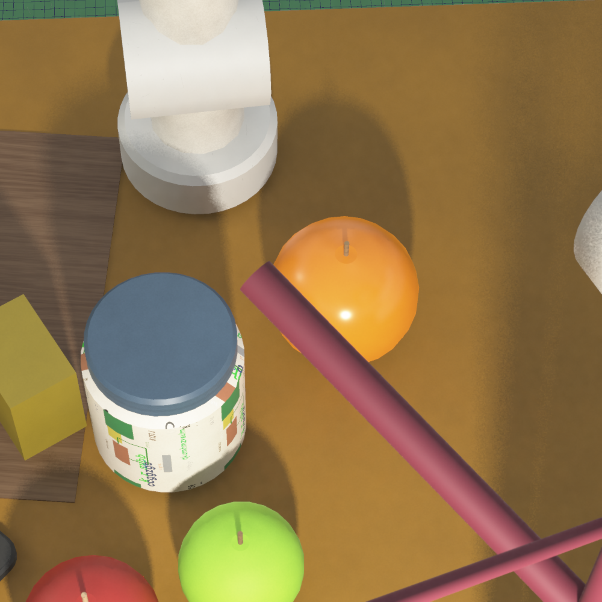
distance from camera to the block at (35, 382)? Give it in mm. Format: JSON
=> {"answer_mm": 834}
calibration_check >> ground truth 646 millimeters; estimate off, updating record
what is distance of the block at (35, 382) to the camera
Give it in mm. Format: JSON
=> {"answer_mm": 646}
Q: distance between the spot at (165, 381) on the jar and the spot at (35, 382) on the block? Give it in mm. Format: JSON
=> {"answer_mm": 60}
